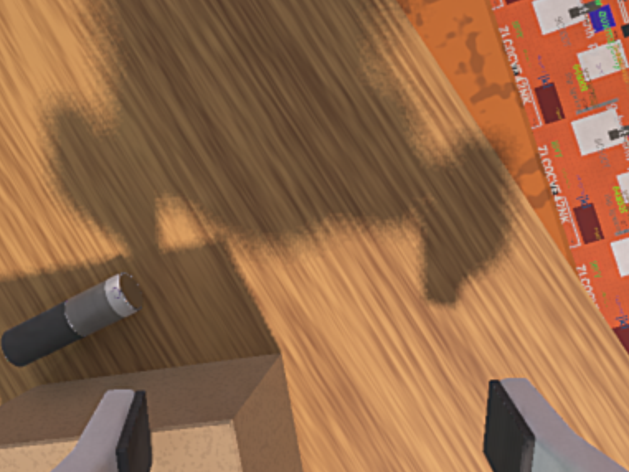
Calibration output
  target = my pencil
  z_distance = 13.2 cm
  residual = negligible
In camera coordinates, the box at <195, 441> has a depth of 15.1 cm.
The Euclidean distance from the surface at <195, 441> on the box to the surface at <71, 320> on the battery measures 7.9 cm.
